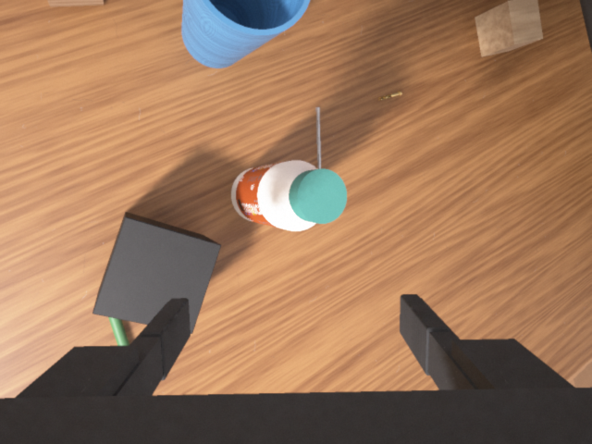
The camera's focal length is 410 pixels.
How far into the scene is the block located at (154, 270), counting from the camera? 245 millimeters
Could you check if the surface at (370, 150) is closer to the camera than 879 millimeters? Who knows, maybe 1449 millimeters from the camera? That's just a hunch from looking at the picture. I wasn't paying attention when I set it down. Yes
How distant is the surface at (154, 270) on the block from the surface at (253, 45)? 147 millimeters
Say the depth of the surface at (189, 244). 252 millimeters
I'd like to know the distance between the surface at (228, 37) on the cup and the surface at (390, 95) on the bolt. 187 millimeters
